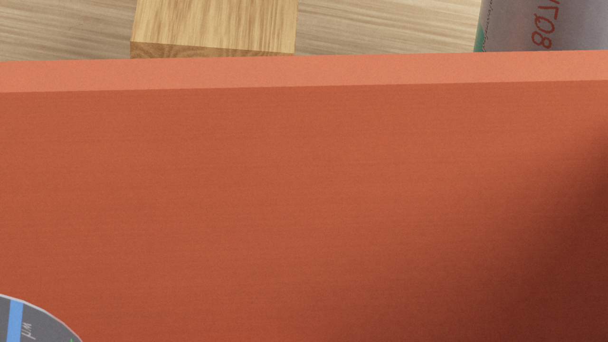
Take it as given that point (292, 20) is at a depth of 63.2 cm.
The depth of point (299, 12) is 73.2 cm.
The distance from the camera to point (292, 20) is 63.2 cm.
